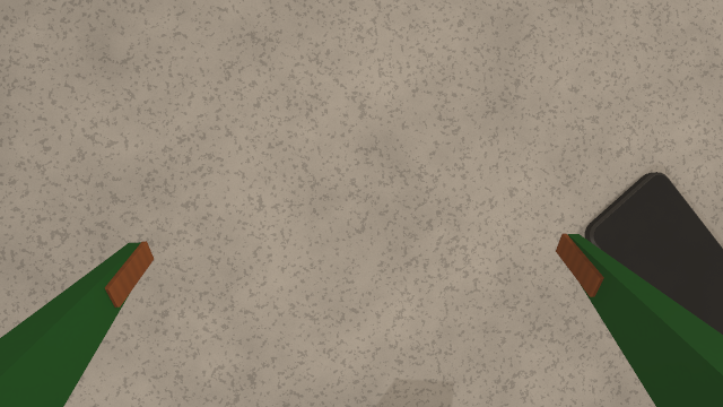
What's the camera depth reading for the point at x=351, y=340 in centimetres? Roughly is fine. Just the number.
24

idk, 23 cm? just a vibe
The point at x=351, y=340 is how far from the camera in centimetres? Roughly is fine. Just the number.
24

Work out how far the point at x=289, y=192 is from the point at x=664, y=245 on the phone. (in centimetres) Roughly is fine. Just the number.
27

